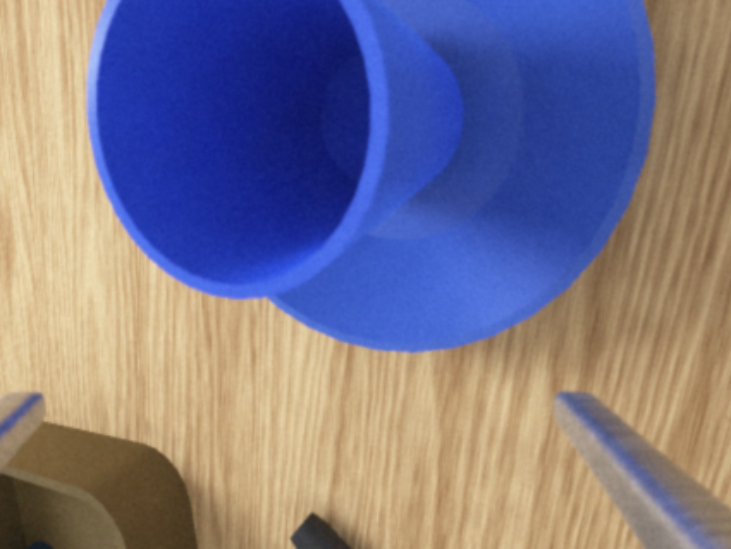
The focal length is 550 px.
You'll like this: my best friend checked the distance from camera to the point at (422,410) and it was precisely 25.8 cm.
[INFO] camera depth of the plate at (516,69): 20.2 cm
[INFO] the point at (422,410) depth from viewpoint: 25.8 cm
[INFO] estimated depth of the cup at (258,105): 19.8 cm
